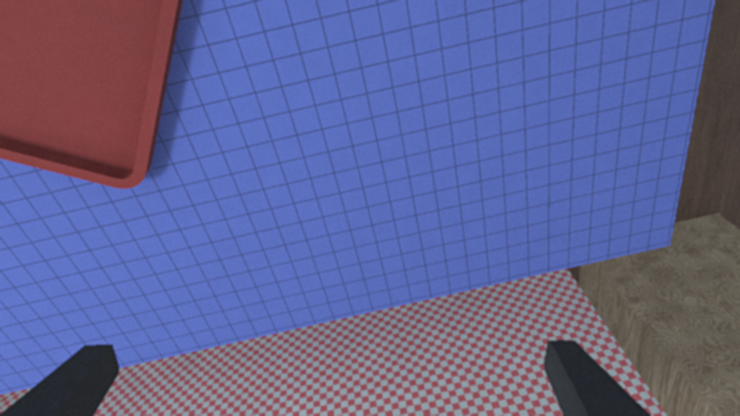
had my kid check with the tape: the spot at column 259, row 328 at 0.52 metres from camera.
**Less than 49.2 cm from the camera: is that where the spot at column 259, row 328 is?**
no

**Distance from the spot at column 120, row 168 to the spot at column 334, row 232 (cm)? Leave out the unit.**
19

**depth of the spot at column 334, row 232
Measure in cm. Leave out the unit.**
46.2

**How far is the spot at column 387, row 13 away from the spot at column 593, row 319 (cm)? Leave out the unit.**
63.2

